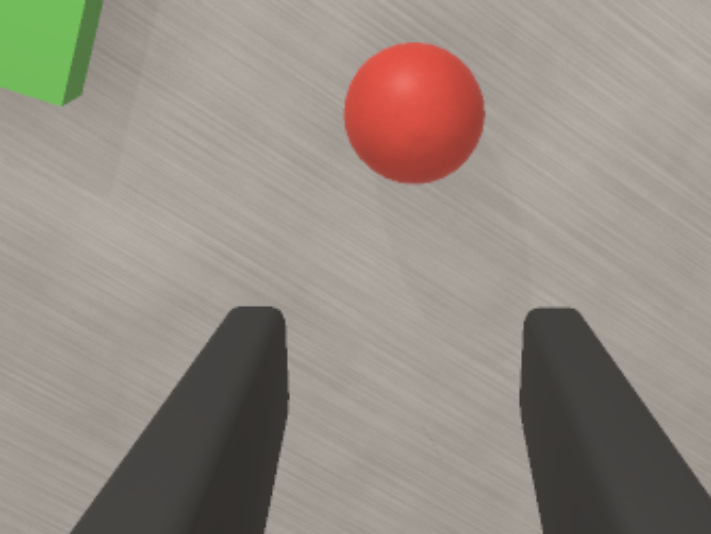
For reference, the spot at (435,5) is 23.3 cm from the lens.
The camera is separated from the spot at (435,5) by 23.3 cm.
